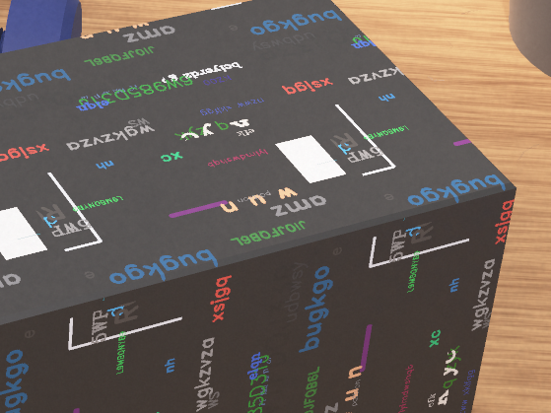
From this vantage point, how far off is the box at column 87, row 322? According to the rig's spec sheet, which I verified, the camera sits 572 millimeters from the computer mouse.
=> Roughly 352 millimeters
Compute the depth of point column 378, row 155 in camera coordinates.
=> Roughly 387 millimeters
